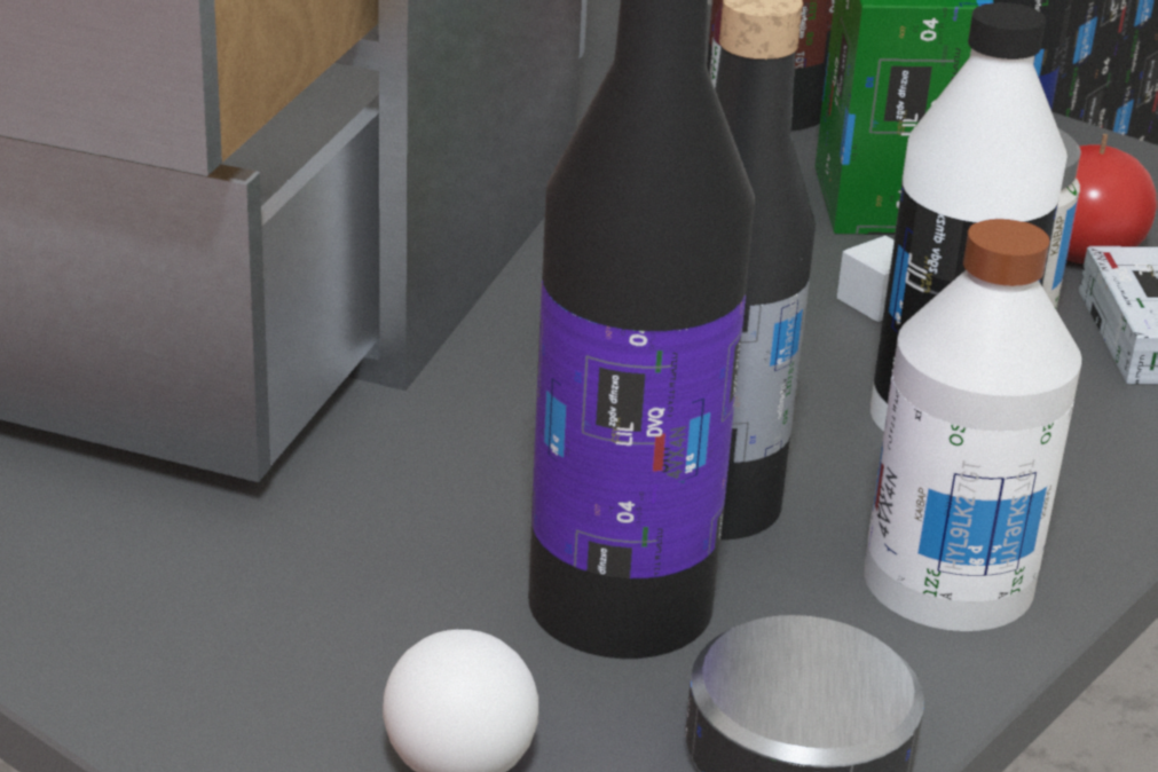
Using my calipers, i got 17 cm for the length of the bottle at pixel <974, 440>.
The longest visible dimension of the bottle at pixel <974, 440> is 17 cm.
